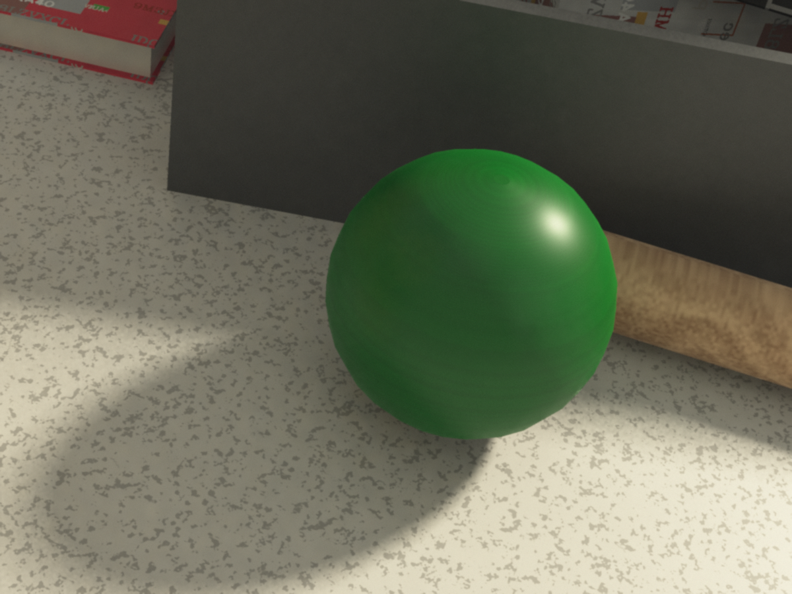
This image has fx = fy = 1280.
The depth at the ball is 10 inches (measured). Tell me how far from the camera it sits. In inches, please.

10 inches, as you mentioned.

